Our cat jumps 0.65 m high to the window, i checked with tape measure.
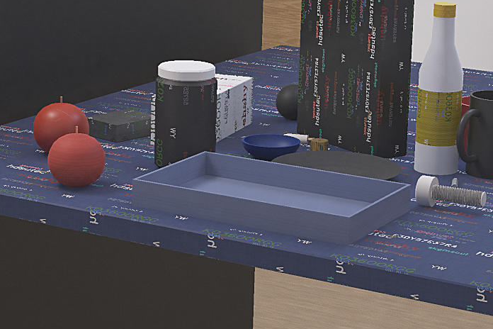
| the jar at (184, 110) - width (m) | 0.08 |
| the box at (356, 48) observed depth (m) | 2.32 |
